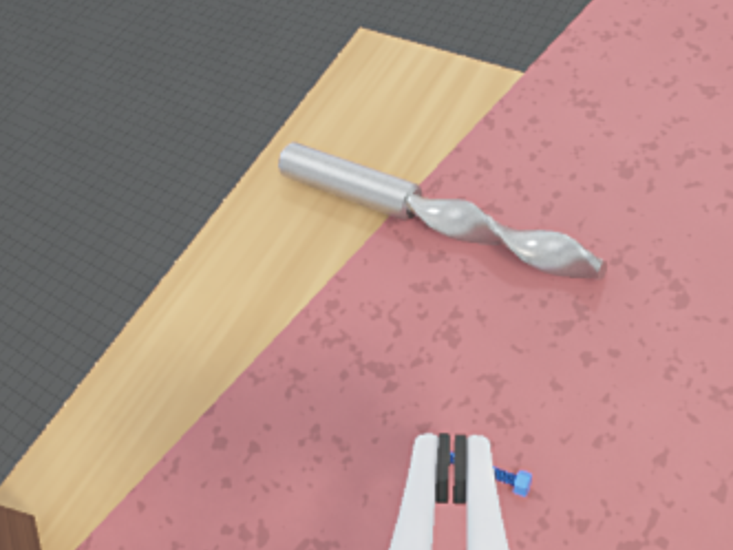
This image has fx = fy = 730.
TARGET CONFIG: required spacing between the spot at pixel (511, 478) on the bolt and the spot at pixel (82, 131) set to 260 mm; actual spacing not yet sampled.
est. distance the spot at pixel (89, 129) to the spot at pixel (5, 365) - 487 mm
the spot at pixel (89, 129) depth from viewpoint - 1506 mm
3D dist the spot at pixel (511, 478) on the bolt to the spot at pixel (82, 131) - 1495 mm
